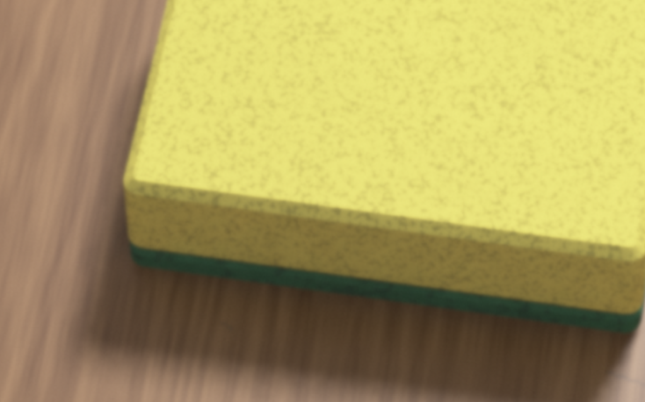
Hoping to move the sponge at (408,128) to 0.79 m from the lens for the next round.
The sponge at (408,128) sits 0.91 m from the camera.
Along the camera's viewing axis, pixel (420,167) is 0.904 m out.
